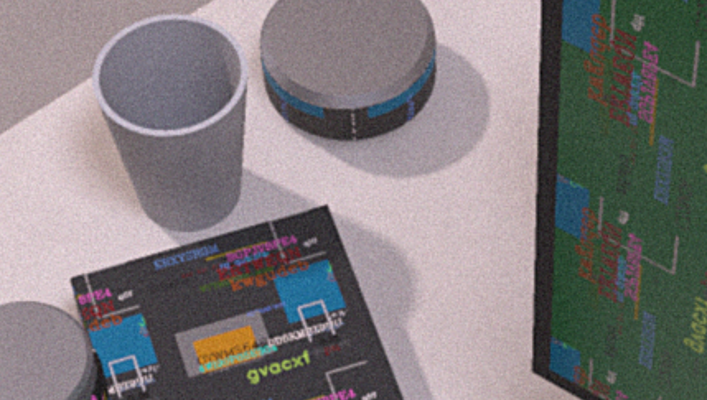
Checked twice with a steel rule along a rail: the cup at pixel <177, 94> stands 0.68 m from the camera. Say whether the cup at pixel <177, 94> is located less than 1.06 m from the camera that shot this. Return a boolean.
true
